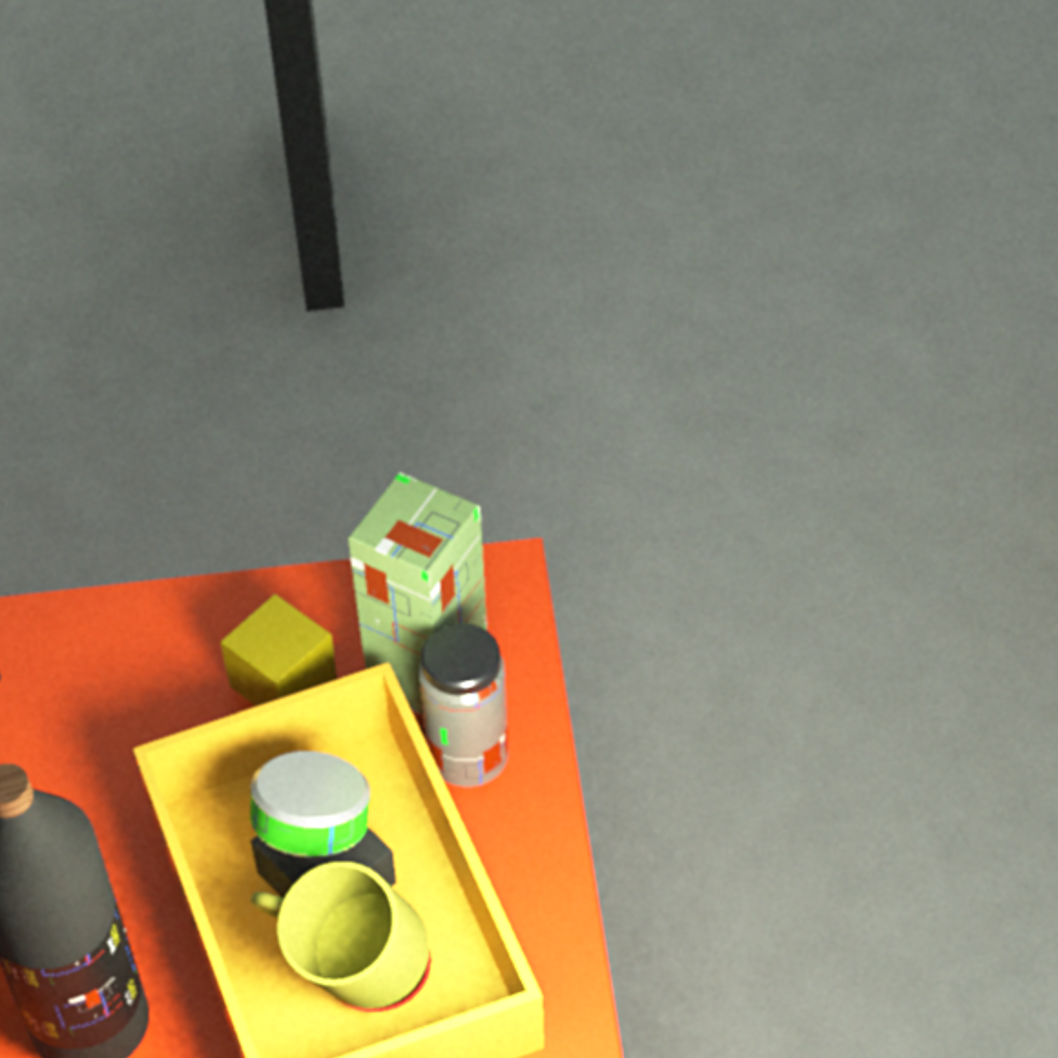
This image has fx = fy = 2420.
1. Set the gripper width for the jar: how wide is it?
0.06 m
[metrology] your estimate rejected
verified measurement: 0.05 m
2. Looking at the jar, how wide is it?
0.05 m
